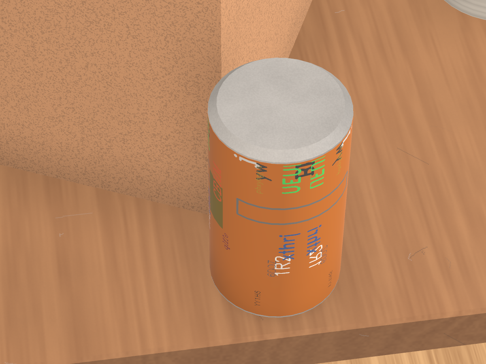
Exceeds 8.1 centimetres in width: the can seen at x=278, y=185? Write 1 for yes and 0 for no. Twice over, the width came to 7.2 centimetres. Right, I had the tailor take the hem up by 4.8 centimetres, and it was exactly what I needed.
0.

